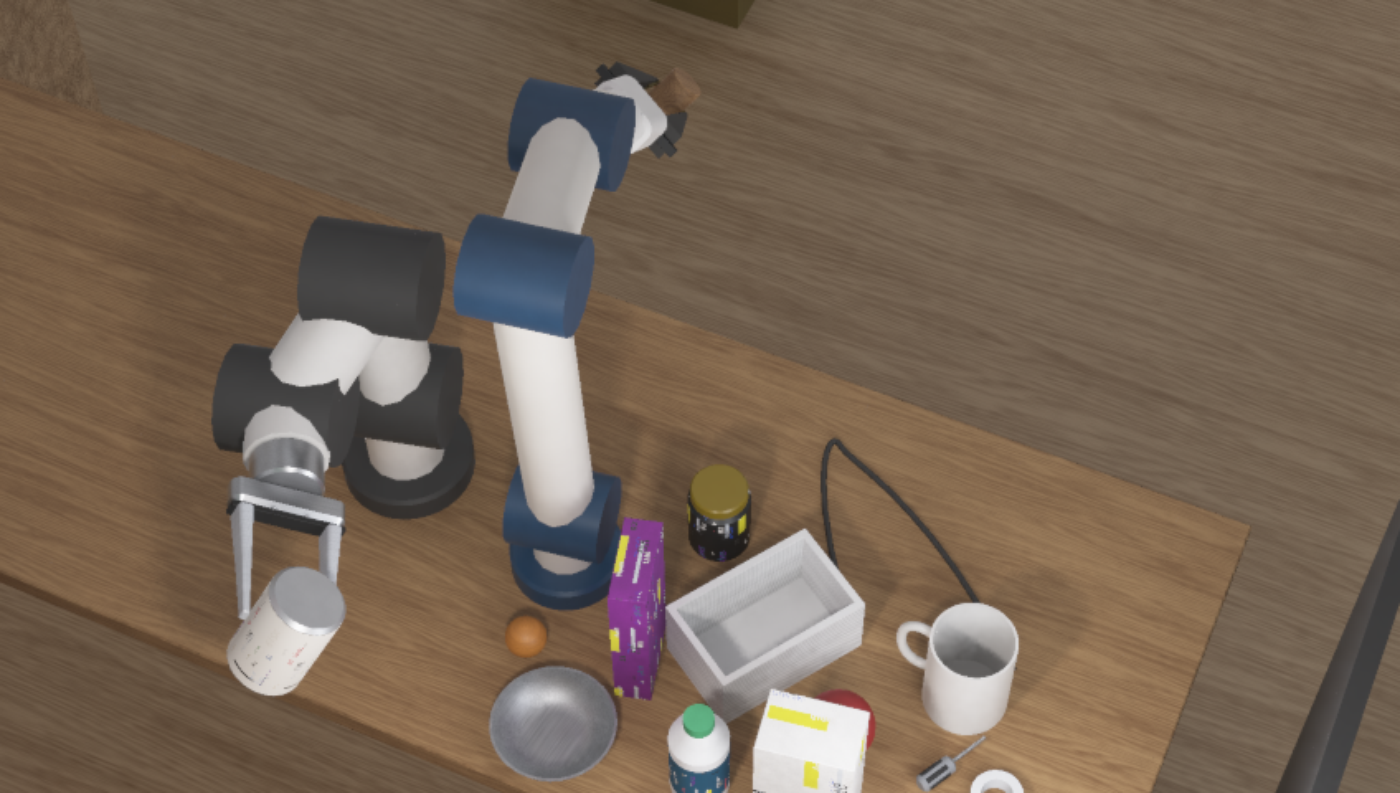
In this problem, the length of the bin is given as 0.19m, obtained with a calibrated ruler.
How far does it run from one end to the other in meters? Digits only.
0.19

